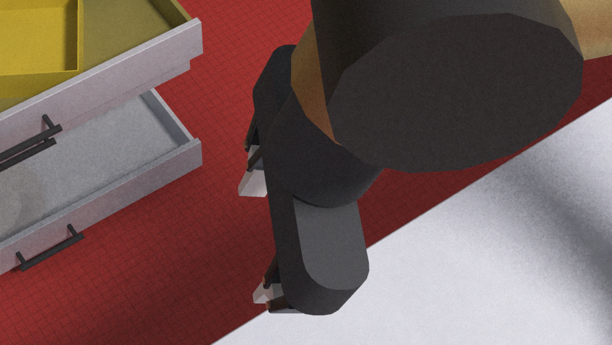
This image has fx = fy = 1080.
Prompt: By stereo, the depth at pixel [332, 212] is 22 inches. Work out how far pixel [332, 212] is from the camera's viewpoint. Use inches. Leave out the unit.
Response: 22

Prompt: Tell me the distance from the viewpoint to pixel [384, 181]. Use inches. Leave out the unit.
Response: 75.5

